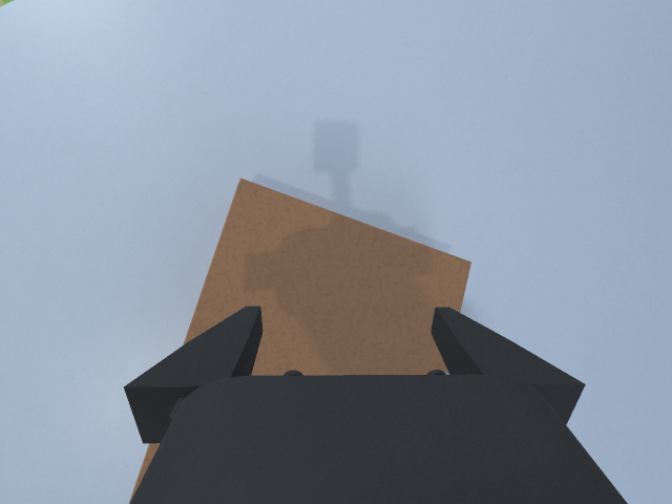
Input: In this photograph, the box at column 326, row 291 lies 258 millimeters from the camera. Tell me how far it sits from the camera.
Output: 258 millimeters
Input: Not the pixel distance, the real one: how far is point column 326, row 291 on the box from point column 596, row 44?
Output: 564 millimeters
